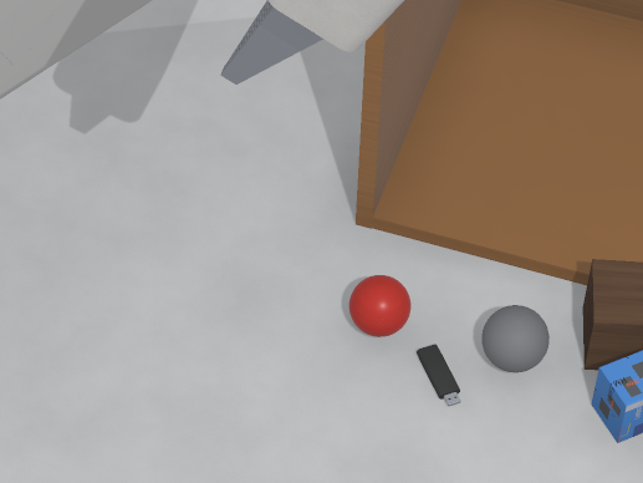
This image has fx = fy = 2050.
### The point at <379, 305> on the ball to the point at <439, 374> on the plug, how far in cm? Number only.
5.3

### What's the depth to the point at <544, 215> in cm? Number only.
126.5

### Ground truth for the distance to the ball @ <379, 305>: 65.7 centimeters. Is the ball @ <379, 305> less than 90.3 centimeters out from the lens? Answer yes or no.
Yes.

